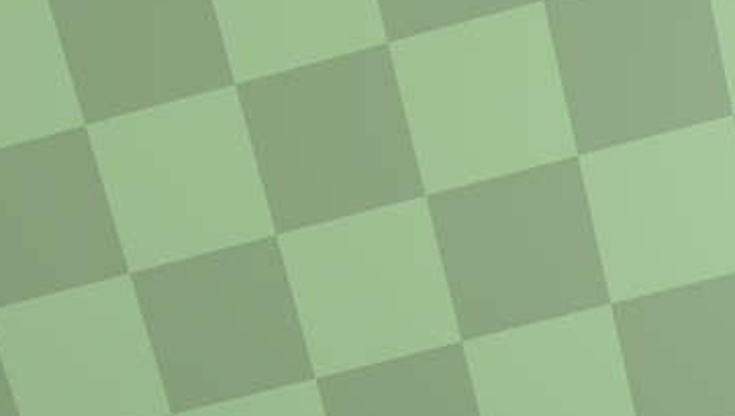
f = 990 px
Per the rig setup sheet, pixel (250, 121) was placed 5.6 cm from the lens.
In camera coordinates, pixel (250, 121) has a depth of 5.6 cm.
